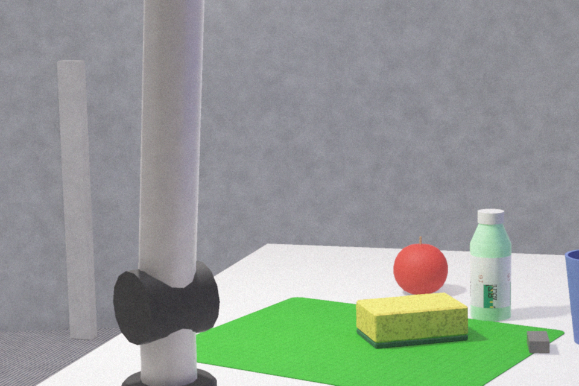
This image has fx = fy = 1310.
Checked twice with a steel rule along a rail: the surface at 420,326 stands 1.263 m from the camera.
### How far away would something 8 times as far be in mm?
10104 mm

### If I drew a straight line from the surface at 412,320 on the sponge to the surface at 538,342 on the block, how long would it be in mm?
121 mm

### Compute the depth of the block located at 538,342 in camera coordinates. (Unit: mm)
1227 mm

